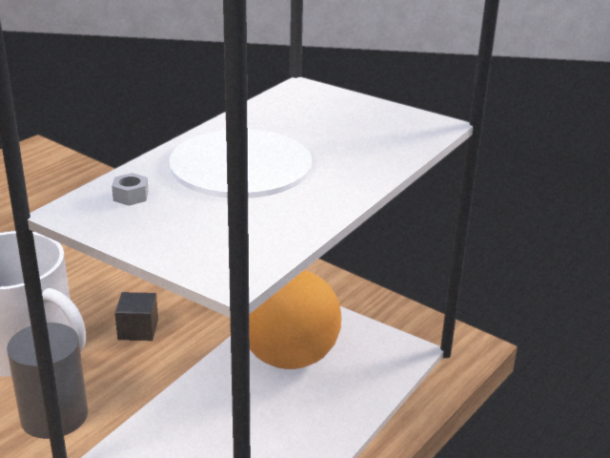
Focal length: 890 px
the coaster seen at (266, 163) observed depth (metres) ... 0.559
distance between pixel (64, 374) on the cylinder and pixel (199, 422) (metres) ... 0.103
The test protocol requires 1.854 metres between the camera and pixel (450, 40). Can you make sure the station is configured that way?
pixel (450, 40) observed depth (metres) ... 3.824
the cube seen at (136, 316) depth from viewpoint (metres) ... 0.726
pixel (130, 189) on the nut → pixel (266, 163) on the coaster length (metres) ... 0.091
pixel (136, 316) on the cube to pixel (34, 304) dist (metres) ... 0.201
